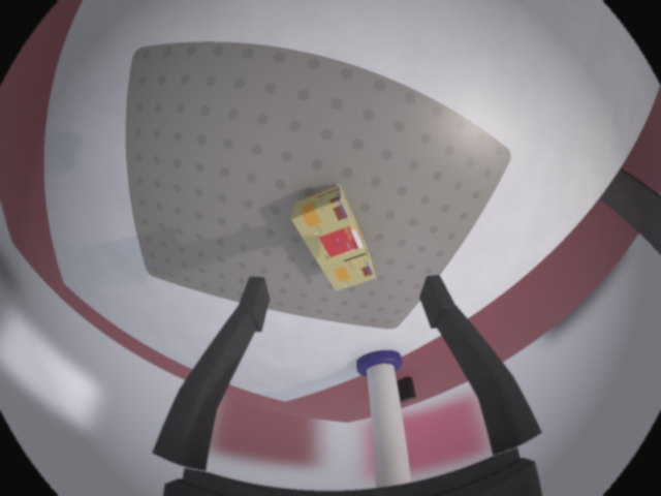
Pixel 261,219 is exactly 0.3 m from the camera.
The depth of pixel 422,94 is 0.203 m.
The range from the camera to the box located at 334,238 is 0.264 m.
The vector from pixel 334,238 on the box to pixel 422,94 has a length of 0.2 m.
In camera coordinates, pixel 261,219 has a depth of 0.3 m.
